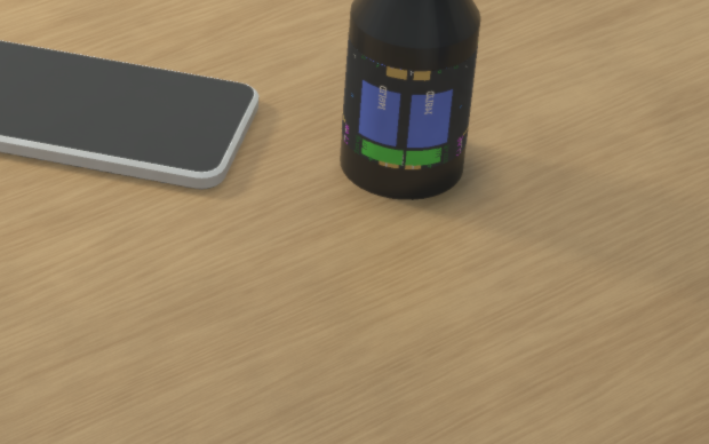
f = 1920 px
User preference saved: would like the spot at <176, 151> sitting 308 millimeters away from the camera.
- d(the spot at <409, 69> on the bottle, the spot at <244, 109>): 94 millimeters
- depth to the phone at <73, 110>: 778 millimeters
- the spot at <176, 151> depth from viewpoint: 759 millimeters
